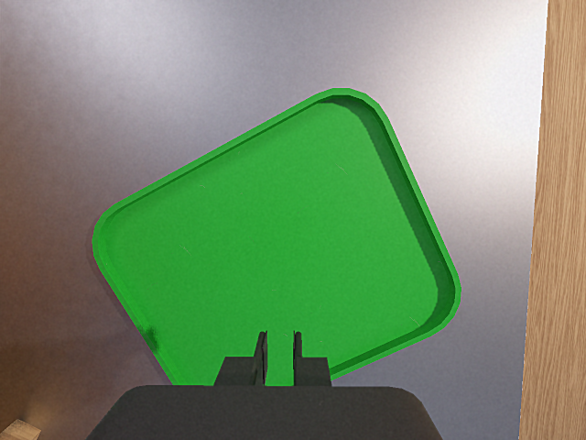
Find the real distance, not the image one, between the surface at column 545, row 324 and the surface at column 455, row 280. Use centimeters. 128.8 cm
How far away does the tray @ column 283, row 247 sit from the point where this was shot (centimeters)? 26.1 cm
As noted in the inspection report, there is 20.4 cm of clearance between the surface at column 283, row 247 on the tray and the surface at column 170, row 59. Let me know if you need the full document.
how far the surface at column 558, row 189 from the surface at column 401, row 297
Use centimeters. 120.2 cm
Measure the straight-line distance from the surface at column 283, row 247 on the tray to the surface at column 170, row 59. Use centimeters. 20.4 cm
